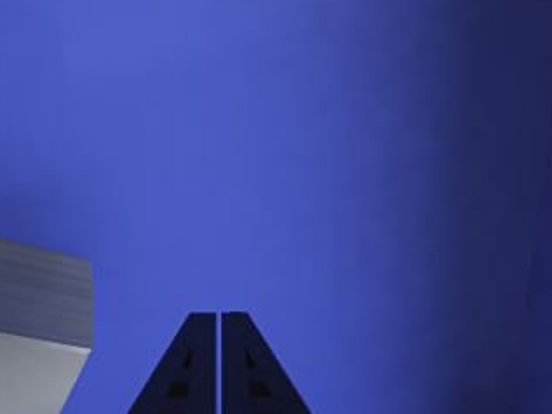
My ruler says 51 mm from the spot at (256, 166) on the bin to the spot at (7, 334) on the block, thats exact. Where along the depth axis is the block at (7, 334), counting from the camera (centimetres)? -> About 10.4 centimetres
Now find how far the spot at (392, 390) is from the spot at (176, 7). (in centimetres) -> About 11.4 centimetres
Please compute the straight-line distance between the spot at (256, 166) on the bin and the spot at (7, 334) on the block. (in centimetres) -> 5.1 centimetres
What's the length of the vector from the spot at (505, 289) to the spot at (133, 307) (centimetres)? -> About 8.4 centimetres
